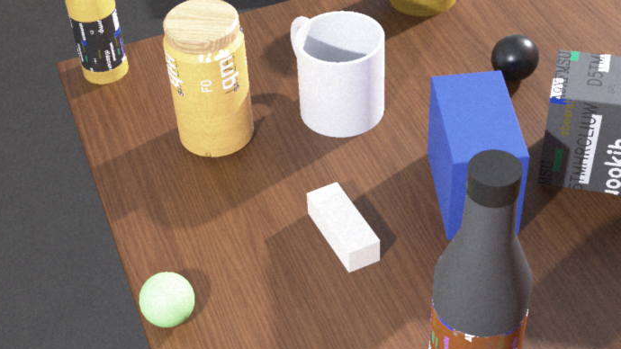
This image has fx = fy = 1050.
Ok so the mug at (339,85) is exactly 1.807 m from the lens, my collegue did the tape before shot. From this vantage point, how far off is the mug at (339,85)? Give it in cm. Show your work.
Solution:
Depth: about 180.7 cm (given)
Answer: 180.7 cm
